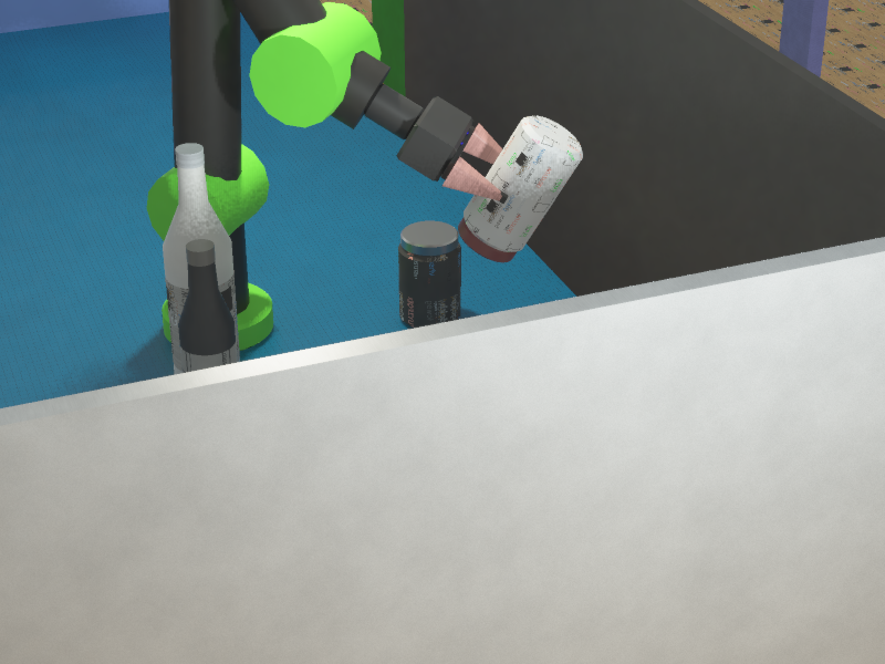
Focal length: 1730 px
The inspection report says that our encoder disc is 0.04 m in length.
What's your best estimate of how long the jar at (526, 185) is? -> approx. 0.16 m
